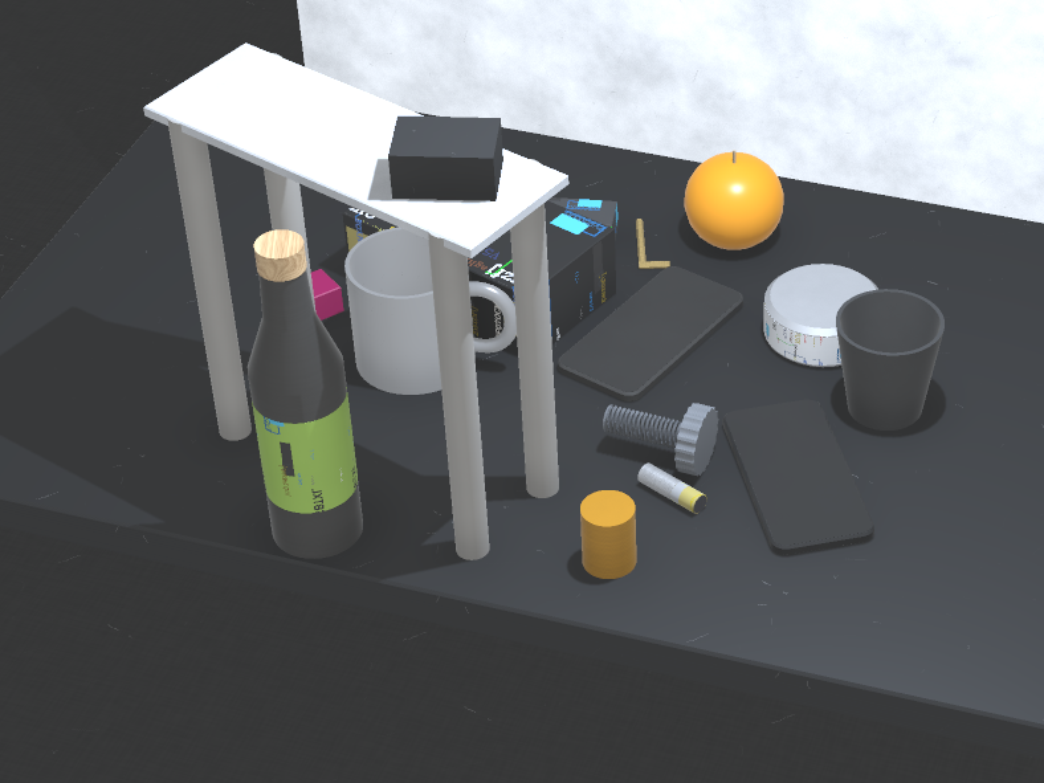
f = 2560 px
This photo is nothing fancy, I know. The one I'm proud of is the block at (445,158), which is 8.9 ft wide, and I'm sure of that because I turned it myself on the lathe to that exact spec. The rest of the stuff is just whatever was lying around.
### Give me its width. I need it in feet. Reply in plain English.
Roughly 0.2 ft. The 8.9 ft figure must have the wrong number or unit.

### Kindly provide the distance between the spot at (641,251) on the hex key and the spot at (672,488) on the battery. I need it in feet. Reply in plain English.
My estimate is 0.9 ft.

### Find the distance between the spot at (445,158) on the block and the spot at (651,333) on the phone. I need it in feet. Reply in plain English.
About 1.2 ft.

